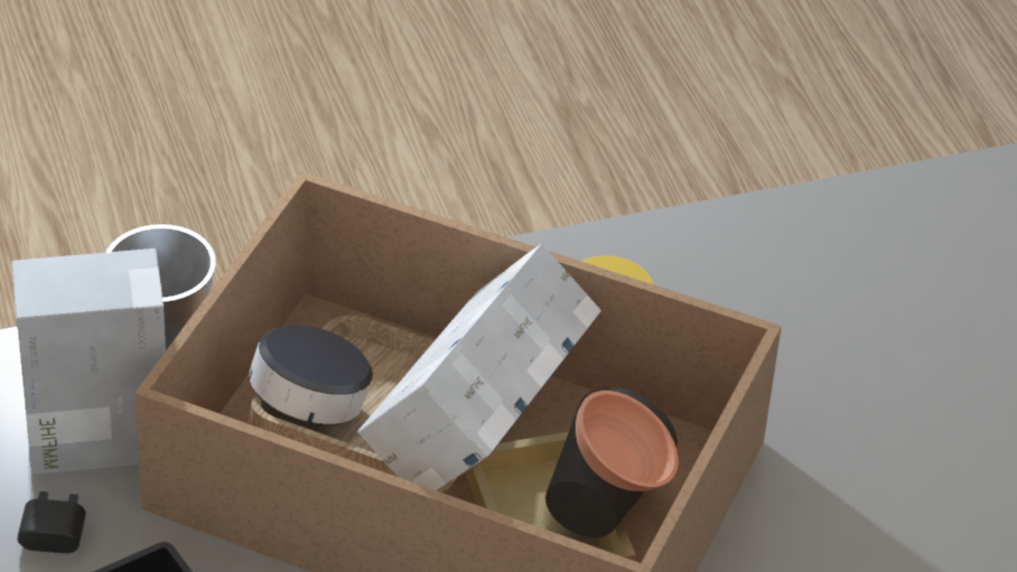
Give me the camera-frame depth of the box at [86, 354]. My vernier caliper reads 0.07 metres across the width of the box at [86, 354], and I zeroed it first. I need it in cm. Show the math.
Real span ≈ 7.0 cm (from the question)
Edge pixels: (21, 367), (162, 354)
Apparent span = √((162 - 21)² + (367 - 354)²) = 142 px
Focal length ≈ 2920 px
Distance from the camera = focal length · real span / apparent span = 2920 · 7.0 / 142 = 143.9 cm
